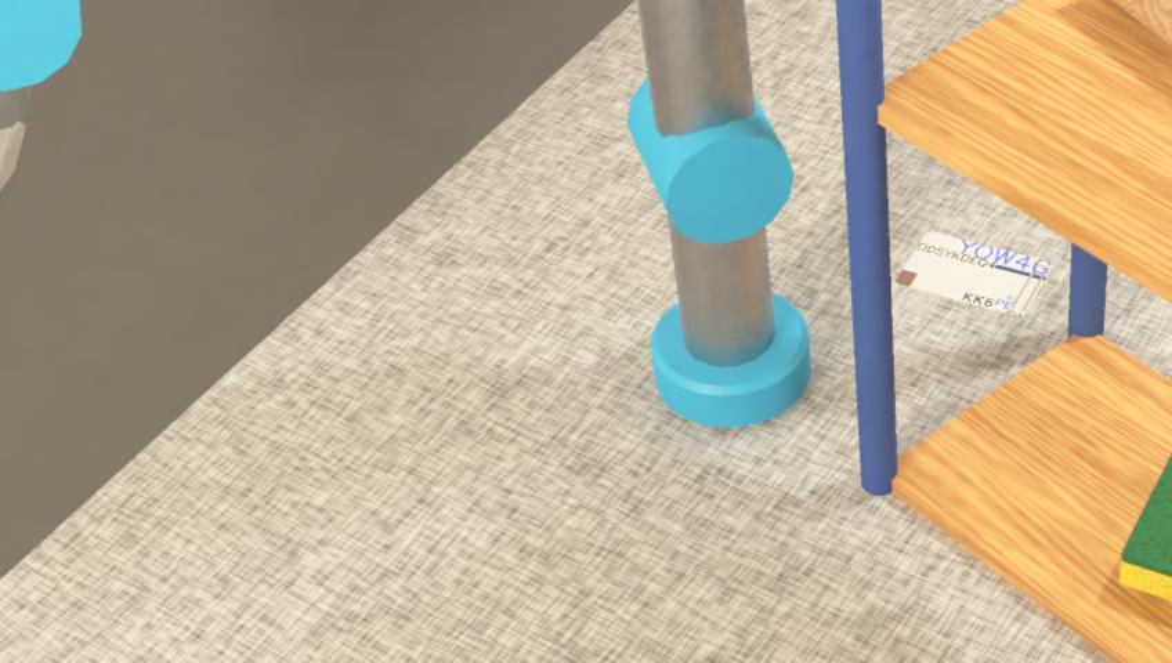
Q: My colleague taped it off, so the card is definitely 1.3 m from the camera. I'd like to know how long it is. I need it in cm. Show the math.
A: Distance: about 130.0 cm, as given
Edges: (911, 256), (1039, 291)
Size in the image = sqrt((1039 - 911)^2 + (291 - 256)^2) = 133 px
Focal length: about 2120 px
True size = distance * size in the image / focal length = 130.0 * 133 / 2120 = 8.2 cm
